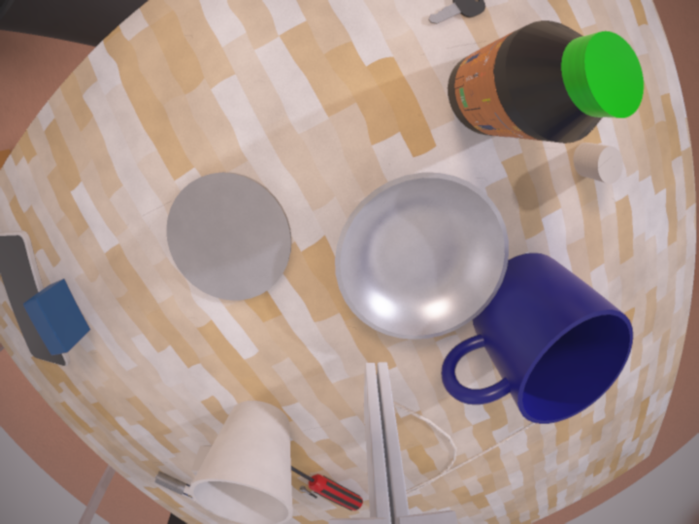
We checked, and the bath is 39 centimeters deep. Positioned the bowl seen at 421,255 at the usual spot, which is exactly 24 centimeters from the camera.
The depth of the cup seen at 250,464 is 22.2 centimeters.
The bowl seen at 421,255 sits 24 centimeters from the camera.
